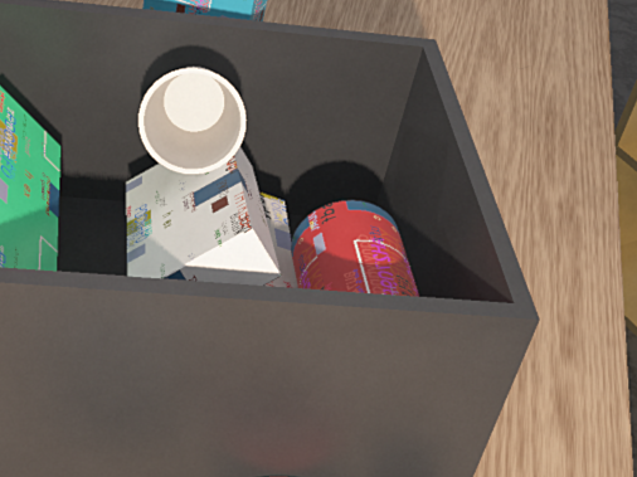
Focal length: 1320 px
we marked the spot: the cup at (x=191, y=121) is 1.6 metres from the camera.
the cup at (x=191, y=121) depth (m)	1.6
